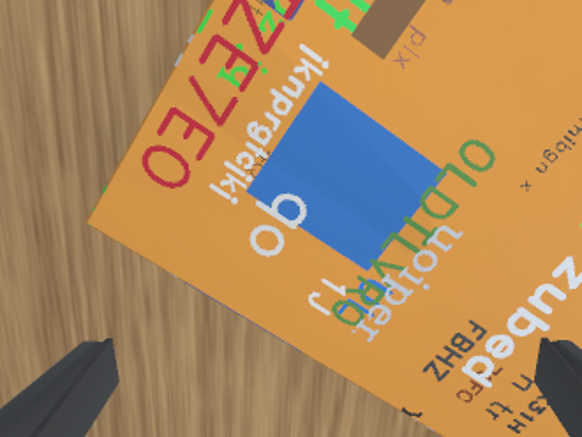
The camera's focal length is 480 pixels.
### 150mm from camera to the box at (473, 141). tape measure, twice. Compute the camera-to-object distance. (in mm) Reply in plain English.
The range from the camera to the box at (473, 141) is 150mm.

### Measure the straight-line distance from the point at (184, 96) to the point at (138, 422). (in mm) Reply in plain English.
As the crow flies, the point at (184, 96) to the point at (138, 422) is 164mm.

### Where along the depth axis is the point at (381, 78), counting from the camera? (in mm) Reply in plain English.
The distance from the camera to the point at (381, 78) is 146mm.

